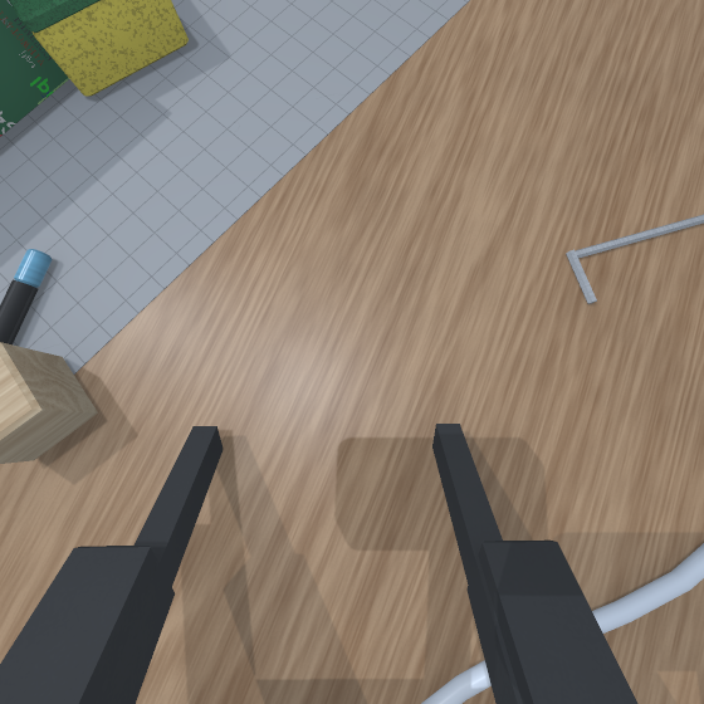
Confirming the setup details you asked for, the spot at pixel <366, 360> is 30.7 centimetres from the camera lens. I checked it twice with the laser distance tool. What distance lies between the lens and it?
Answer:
30.7 centimetres.
